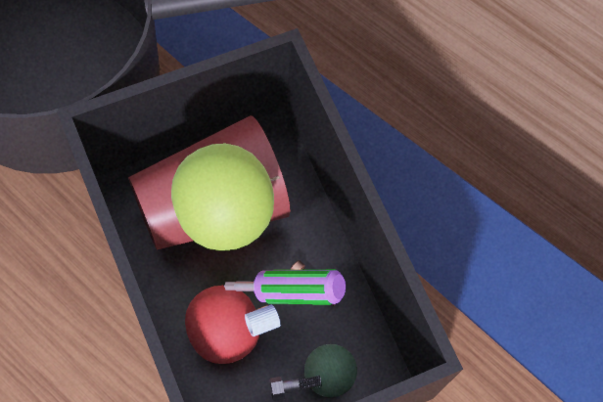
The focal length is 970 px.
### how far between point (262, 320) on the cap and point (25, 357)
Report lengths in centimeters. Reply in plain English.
Close to 20.7 centimetres.

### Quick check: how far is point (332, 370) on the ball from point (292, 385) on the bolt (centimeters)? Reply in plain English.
approx 3.4 centimetres

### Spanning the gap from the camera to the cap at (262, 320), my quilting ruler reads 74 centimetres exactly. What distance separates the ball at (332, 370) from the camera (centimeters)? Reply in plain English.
That's 75.8 centimetres.

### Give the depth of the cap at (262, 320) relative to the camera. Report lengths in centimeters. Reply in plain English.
The stated value is 74 centimetres.

